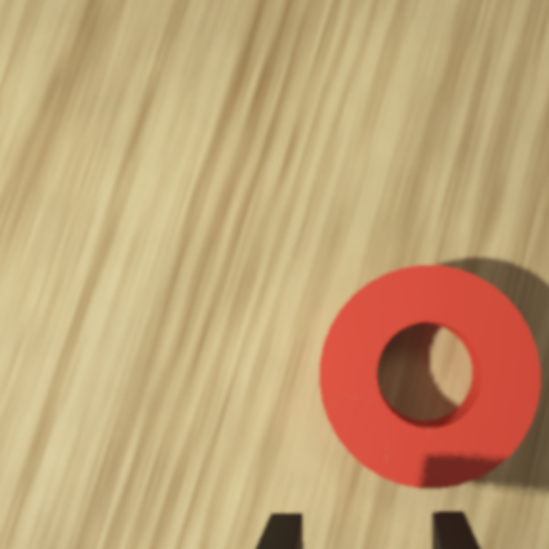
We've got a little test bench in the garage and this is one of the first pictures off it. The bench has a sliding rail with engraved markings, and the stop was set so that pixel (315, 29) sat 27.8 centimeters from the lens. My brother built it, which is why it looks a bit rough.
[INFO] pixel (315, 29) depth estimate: 27.8 centimeters
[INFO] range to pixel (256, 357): 26.5 centimeters
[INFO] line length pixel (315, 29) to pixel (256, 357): 15.5 centimeters
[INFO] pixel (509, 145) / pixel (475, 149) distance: 1.6 centimeters
